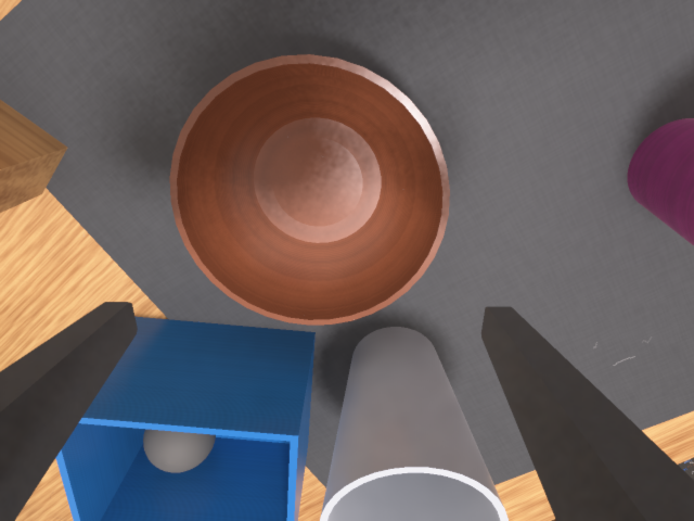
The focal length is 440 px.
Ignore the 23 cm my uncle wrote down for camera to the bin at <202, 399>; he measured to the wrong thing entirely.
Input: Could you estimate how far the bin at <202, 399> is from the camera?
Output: 21 cm
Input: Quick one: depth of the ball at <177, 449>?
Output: 26 cm
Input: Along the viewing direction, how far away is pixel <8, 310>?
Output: 27 cm
